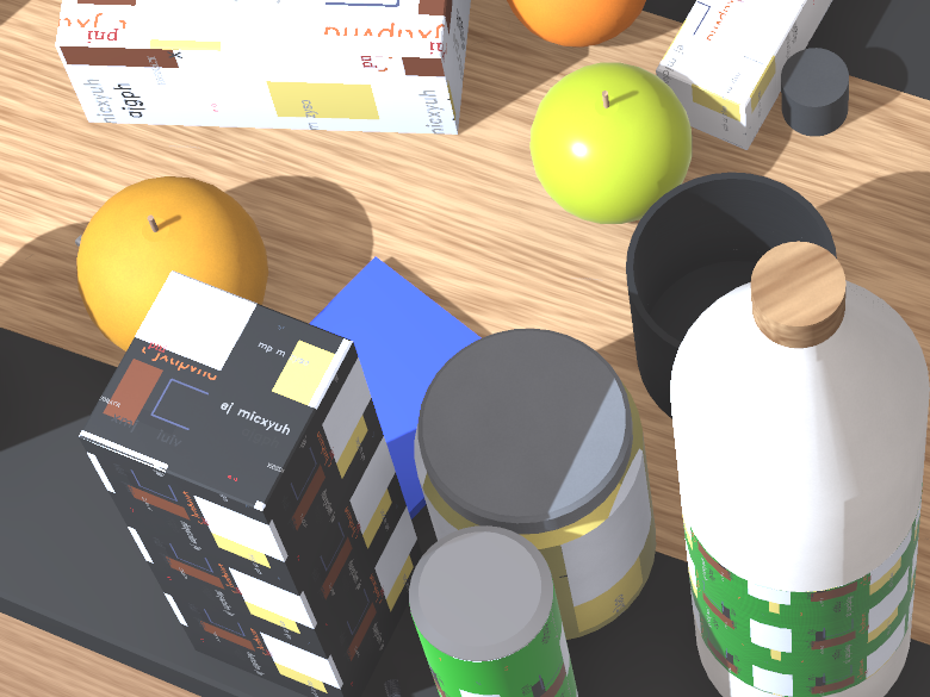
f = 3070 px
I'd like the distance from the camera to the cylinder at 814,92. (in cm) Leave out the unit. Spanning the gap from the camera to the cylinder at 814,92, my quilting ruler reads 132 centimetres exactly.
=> 132
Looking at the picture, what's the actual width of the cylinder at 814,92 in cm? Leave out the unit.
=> 2.9
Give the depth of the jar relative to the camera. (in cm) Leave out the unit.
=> 114.5
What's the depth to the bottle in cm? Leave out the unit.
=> 101.6
